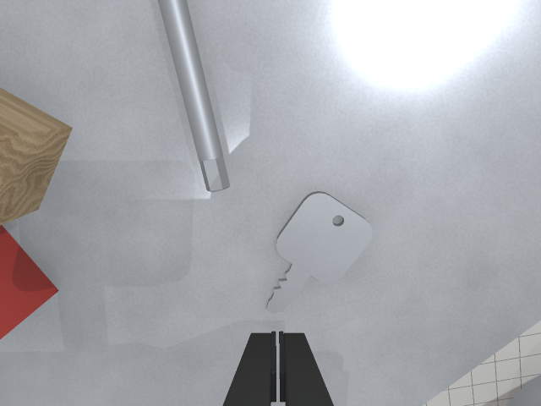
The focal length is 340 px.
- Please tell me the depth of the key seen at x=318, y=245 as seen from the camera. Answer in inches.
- 4.7 inches.
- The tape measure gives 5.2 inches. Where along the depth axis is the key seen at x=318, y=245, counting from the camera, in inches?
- 5.2 inches.
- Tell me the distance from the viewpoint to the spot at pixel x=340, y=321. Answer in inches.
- 5.7 inches.
